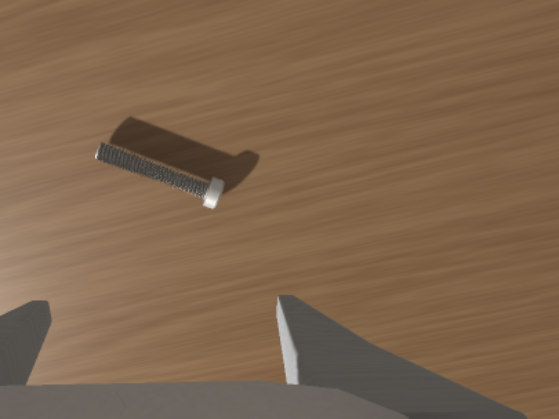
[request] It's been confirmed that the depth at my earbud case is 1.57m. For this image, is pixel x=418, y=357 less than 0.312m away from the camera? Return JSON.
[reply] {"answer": true}
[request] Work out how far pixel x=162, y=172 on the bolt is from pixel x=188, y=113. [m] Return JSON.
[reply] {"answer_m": 0.026}
